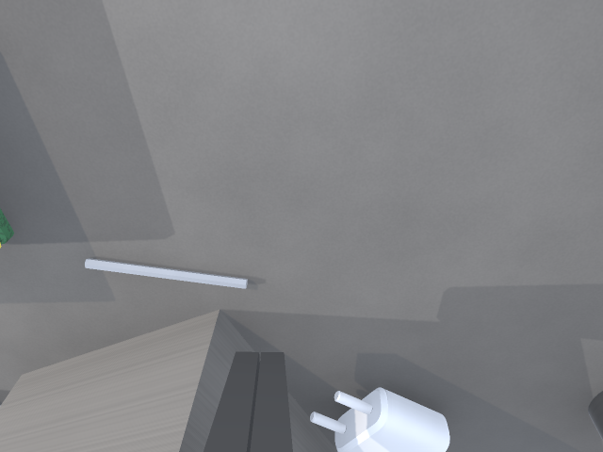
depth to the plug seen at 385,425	16.9 cm
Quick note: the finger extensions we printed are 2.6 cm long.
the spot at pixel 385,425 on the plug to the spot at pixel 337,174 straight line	10.6 cm
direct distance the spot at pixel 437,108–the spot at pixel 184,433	11.5 cm
